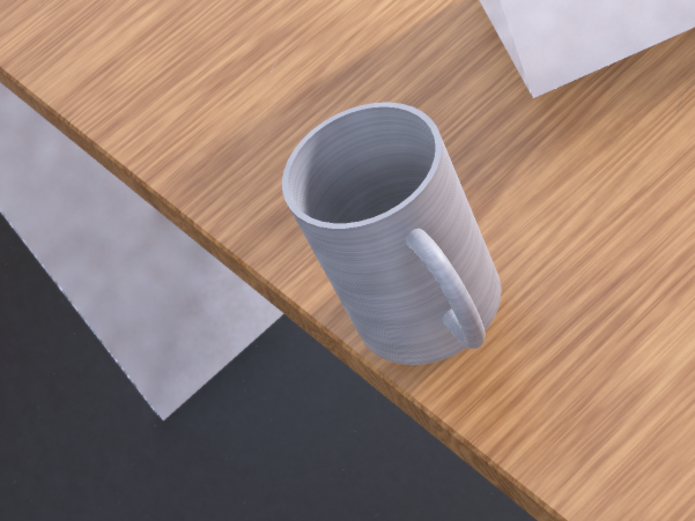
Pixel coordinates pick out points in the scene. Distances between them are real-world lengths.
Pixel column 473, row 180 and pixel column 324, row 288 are 101mm apart.
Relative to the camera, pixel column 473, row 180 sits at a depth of 799mm.
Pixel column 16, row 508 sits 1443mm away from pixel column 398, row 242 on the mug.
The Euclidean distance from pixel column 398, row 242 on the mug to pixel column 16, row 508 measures 1443mm.
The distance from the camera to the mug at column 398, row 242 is 664mm.
